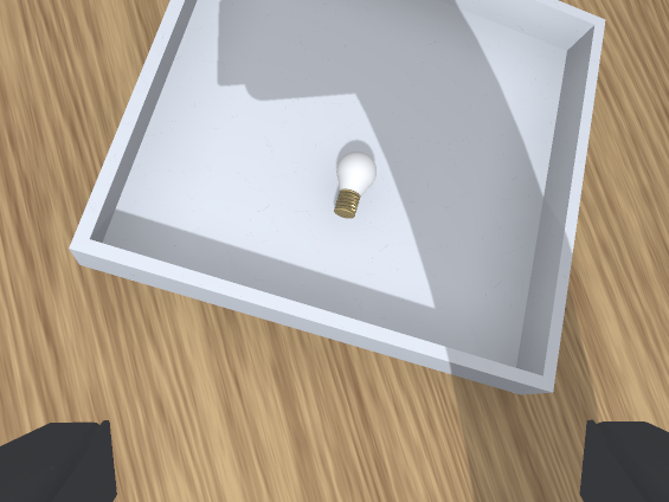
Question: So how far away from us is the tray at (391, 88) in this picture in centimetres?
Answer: 37.4 cm

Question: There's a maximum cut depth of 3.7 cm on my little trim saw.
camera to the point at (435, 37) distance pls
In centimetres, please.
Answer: 39 cm

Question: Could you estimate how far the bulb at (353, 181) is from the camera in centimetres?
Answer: 33.4 cm

